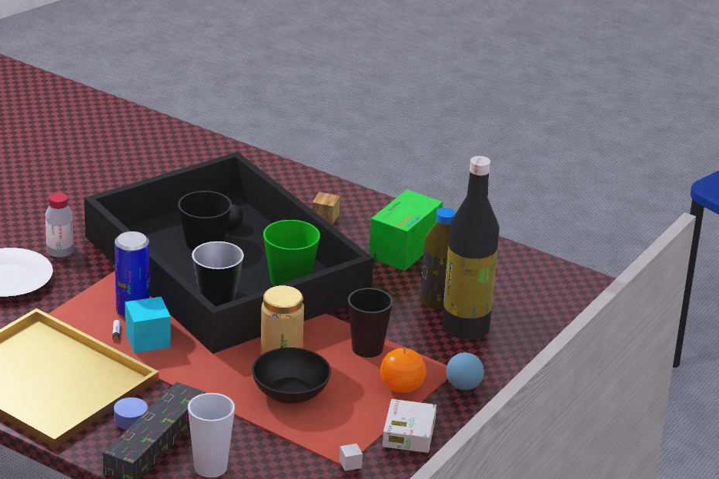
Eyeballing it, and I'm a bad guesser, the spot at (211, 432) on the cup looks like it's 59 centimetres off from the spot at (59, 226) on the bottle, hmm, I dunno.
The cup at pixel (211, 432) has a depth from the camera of 282 centimetres.
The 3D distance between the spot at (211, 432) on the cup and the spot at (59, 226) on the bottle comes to 64 centimetres.
